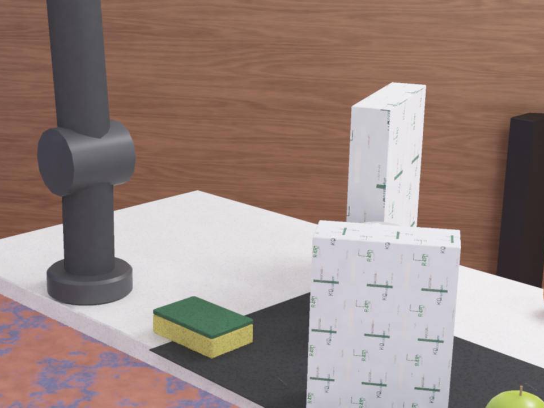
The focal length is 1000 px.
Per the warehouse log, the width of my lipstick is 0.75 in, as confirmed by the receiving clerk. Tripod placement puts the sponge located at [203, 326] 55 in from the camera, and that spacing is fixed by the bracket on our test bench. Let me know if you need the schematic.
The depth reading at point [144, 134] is 179 in.
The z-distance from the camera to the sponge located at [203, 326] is 55 in.
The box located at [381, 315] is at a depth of 47 in.
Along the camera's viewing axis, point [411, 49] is 167 in out.
